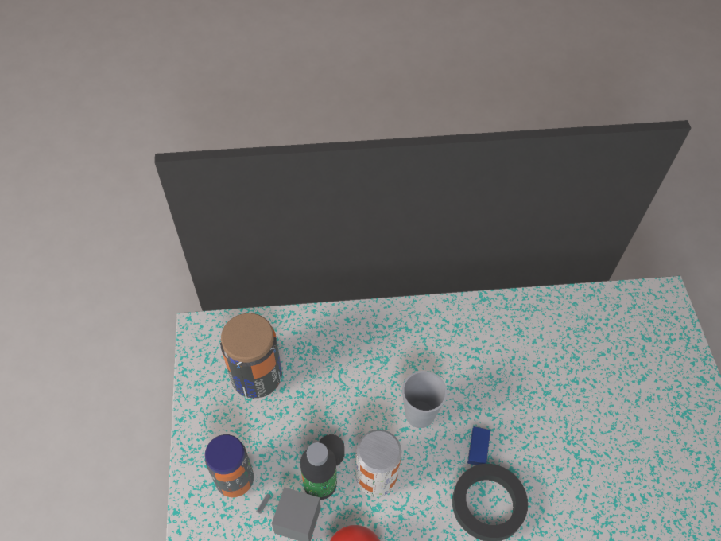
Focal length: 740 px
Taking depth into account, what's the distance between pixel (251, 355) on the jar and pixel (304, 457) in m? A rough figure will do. about 0.17 meters
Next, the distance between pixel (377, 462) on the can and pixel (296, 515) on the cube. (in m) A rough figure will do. about 0.15 meters
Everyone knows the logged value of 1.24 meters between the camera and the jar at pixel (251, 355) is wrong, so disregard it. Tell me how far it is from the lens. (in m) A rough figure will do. about 1.13 meters
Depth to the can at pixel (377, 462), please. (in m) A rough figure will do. about 1.07 meters
